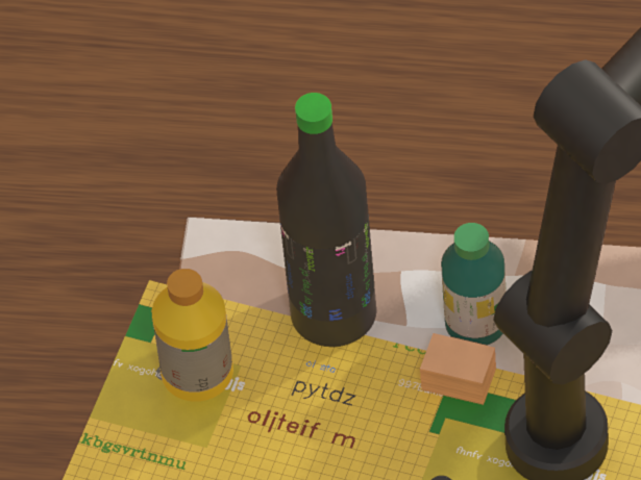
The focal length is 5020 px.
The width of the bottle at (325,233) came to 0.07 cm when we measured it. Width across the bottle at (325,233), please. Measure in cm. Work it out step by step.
0.07 cm can't be right, so I'll go by the picture.
Depth ≈ 425.6 cm
Endpoints: (280, 224), (368, 215)
Size in pixels = √((368 − 280)² + (224 − 215)²) = 88 px
Physical size = depth × size in pixels ÷ focal length = 425.6 × 88 ÷ 5020 = 7.5 cm
